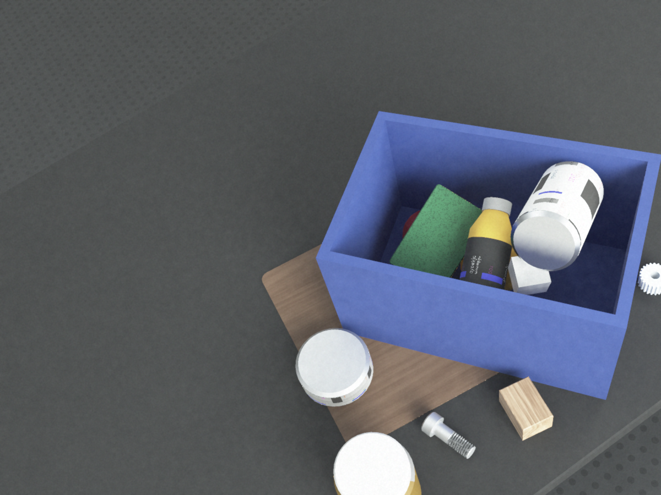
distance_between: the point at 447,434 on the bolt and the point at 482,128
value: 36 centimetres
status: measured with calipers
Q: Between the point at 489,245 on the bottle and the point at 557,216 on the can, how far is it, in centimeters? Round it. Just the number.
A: 11
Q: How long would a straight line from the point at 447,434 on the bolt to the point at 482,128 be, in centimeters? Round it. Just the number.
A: 36
